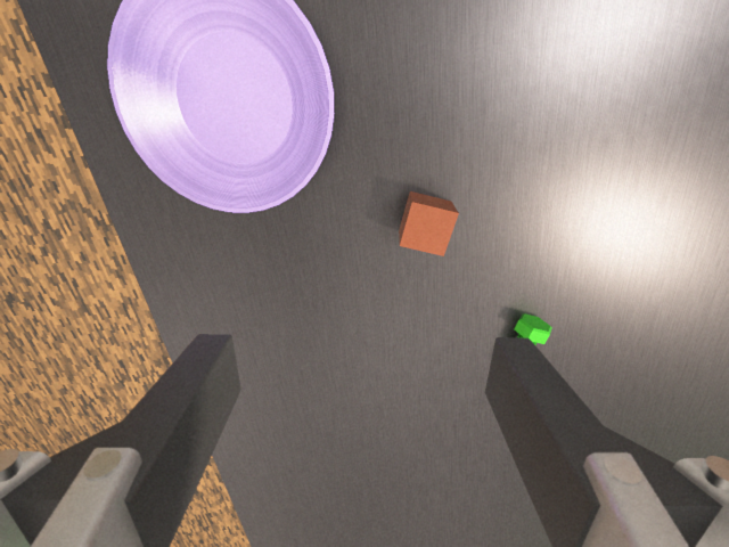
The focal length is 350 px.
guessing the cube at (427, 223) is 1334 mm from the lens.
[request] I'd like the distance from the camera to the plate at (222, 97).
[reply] 243 mm.
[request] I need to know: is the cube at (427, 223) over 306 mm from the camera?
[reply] No.
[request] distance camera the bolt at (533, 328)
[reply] 283 mm.
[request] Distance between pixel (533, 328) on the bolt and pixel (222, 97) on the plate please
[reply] 289 mm.
